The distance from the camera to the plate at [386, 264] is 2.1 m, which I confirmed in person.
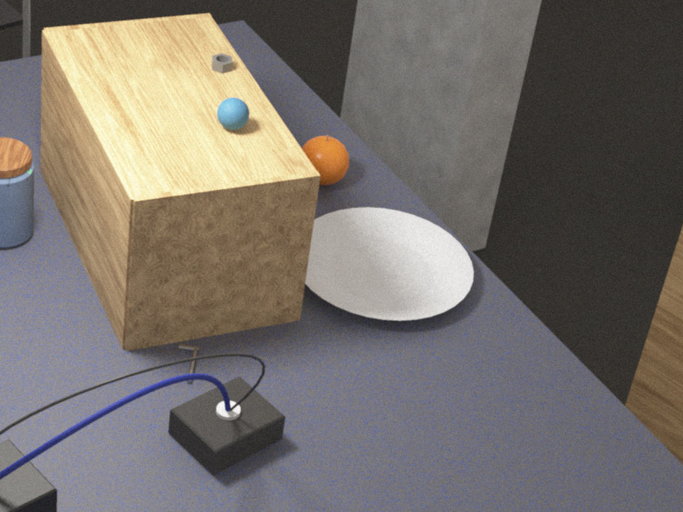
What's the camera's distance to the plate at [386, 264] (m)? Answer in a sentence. In camera coordinates, the plate at [386, 264] has a depth of 2.1 m.
